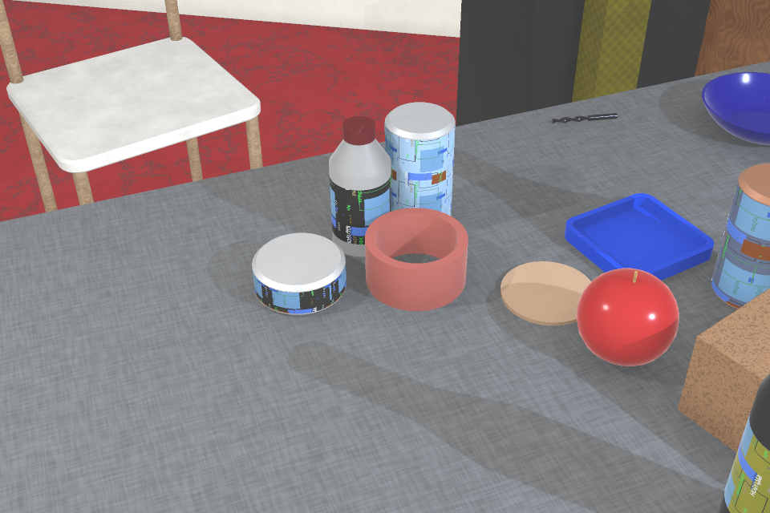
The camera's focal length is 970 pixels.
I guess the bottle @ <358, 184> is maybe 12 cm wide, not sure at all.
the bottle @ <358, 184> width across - 6 cm.
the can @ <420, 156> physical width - 6 cm.
